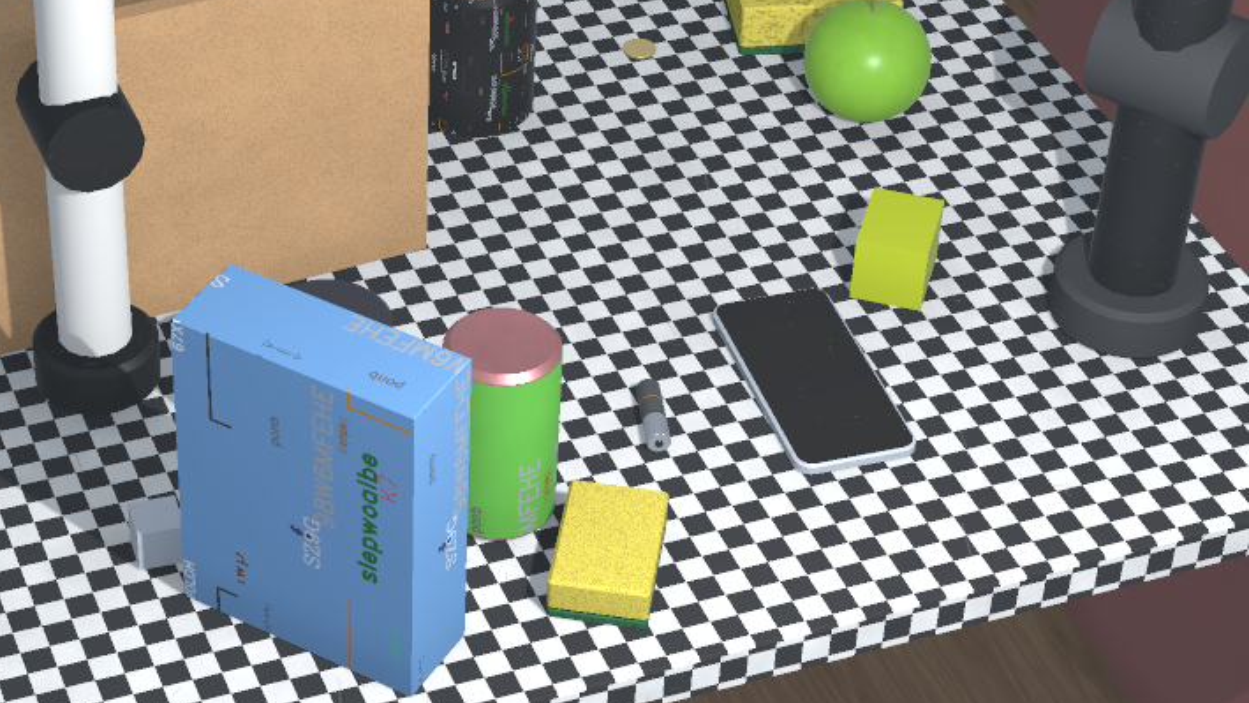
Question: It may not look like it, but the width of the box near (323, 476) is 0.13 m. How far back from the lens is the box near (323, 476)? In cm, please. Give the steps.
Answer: Real span: about 13.0 cm (your figure)
Edges: (178, 477), (467, 484)
Span in the image = sqrt((467 - 178)^2 + (484 - 477)^2) = 289 px
Focal length: about 3200 px
Depth = focal length * real span / span in the image = 3200 * 13.0 / 289 = 143.9 cm
